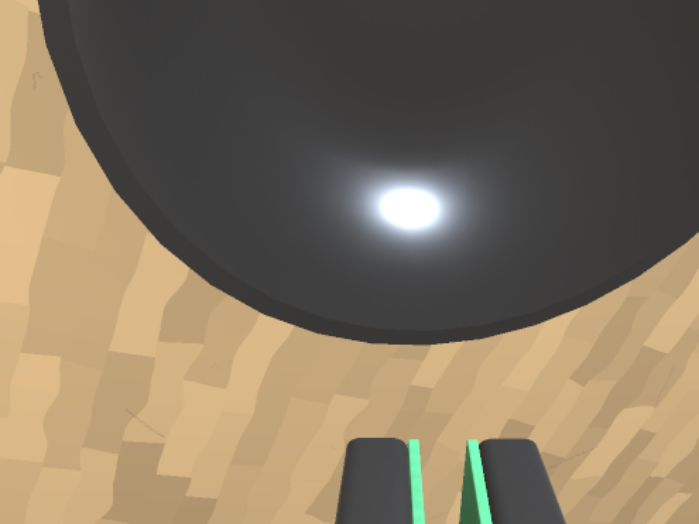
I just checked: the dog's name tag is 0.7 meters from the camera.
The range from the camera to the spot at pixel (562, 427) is 0.19 meters.
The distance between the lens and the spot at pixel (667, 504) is 0.22 meters.
